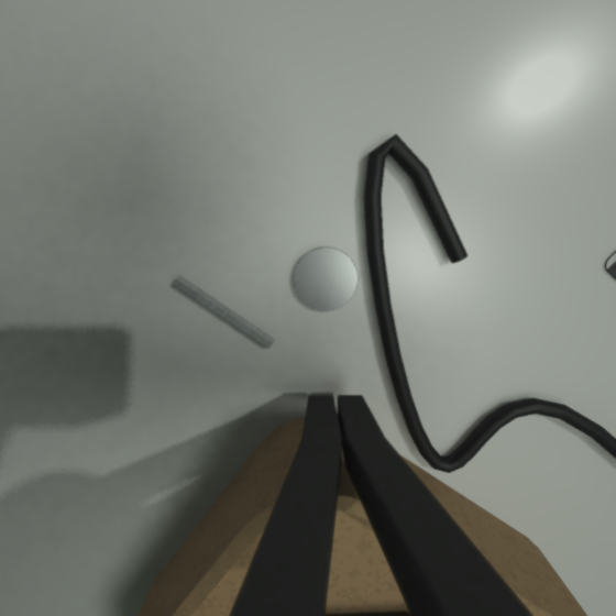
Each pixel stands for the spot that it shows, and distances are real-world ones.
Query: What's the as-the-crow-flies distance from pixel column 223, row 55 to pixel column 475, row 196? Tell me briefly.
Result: Straight line: 8.7 cm.
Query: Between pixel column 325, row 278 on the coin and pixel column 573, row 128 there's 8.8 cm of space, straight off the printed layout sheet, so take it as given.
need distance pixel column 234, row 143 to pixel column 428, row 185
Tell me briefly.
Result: 6 cm
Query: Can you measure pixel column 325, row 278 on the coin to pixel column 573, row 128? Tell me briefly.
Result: 8.8 cm
